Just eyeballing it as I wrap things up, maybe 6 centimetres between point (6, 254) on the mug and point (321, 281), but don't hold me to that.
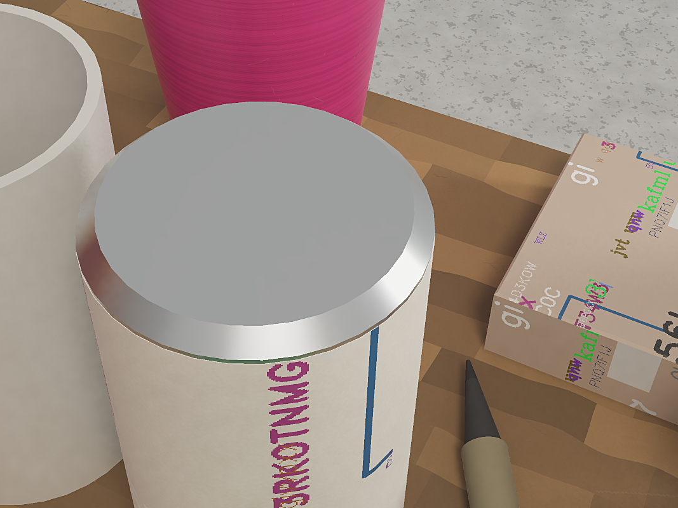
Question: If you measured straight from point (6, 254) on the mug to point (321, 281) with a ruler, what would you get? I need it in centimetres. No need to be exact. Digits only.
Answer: 8

